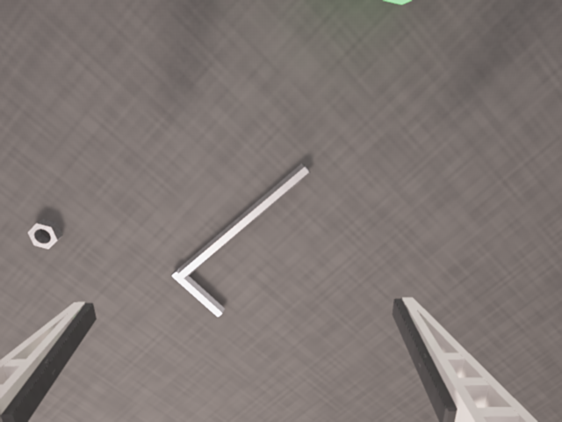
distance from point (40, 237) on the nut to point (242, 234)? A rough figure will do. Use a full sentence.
The distance from point (40, 237) on the nut to point (242, 234) is 8 centimeters.
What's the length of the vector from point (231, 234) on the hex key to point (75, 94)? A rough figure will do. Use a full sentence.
Between point (231, 234) on the hex key and point (75, 94), the distance is 7 centimeters.
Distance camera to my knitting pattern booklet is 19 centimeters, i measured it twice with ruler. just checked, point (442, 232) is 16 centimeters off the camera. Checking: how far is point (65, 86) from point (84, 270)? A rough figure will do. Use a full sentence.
A string stretched from point (65, 86) to point (84, 270) would measure 7 centimeters.
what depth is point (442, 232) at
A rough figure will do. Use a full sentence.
The distance between the lens and point (442, 232) is 16 centimeters.
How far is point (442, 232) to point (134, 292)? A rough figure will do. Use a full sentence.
The direct distance between point (442, 232) and point (134, 292) works out to 13 centimeters.
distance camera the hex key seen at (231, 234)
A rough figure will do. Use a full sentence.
The depth of the hex key seen at (231, 234) is 15 centimeters.
